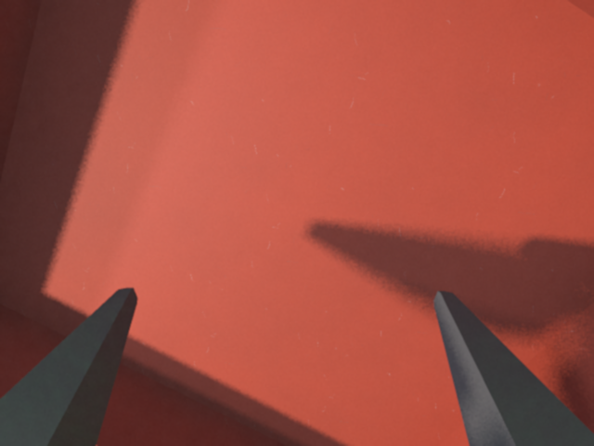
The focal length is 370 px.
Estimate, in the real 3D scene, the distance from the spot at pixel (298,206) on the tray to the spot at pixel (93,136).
Roughly 84 mm in a straight line.
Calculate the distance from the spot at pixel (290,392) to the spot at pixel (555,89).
About 164 mm, straight-line.
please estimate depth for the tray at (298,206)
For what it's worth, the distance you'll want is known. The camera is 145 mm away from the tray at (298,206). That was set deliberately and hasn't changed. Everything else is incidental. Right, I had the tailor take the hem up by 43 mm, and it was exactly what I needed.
No need to estimate: it's 145 mm.
